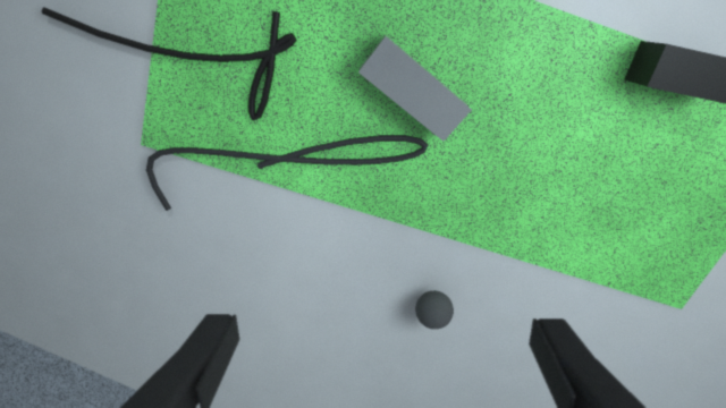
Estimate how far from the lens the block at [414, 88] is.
363 mm

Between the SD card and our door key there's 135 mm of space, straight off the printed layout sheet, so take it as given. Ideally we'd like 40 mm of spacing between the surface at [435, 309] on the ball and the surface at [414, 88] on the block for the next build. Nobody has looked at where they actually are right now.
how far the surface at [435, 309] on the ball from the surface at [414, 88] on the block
219 mm

